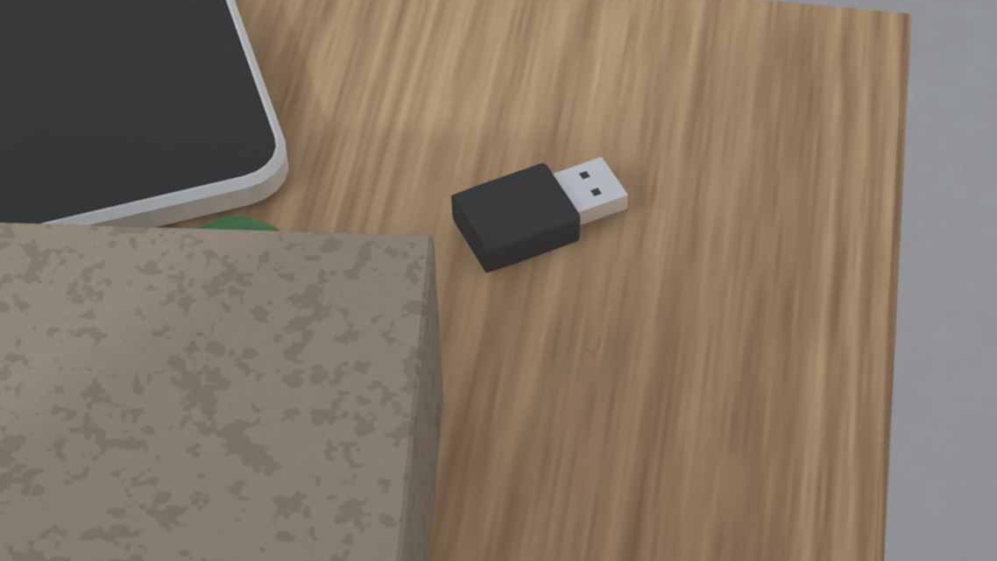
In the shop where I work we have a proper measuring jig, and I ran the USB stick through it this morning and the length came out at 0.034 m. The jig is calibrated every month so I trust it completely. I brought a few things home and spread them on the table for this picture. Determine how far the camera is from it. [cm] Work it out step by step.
Real size = 3.4 cm (your figure)
Edge pixels: (463, 236), (618, 180)
Size in the image = sqrt((618 - 463)^2 + (236 - 180)^2) = 165 px
Focal length ≈ 2120 px
Distance from the camera = focal length * real size / size in the image = 2120 * 3.4 / 165 = 43.7 cm
